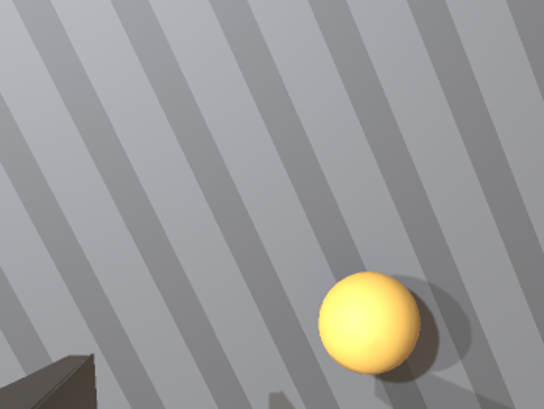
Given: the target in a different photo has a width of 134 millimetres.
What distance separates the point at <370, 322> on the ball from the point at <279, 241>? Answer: about 39 millimetres
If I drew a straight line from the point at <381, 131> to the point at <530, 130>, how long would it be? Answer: about 40 millimetres
